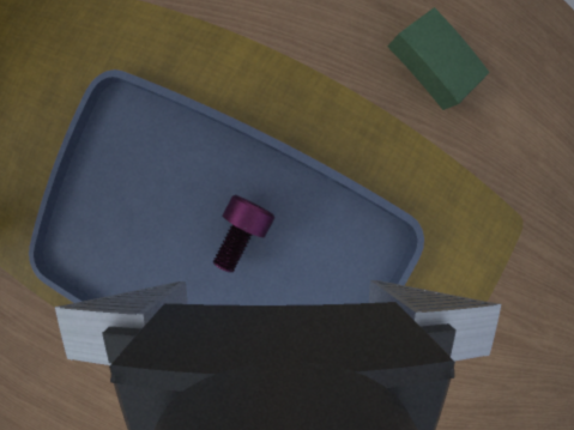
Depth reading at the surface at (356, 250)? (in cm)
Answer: 22 cm
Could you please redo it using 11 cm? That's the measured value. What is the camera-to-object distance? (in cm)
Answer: 11 cm
